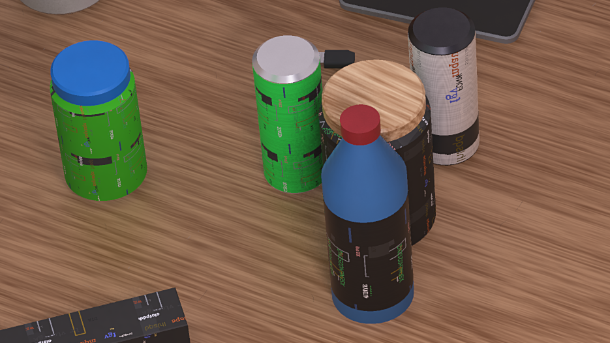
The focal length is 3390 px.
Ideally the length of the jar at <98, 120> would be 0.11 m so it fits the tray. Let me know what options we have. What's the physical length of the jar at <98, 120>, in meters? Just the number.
0.13
